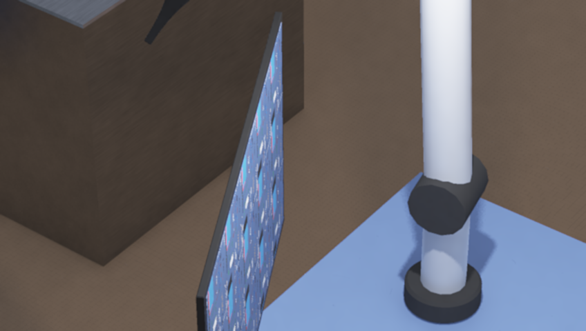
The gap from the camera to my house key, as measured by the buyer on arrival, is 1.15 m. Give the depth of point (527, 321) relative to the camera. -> 2.49 m
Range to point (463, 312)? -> 2.48 m
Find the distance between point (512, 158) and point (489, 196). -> 0.13 m
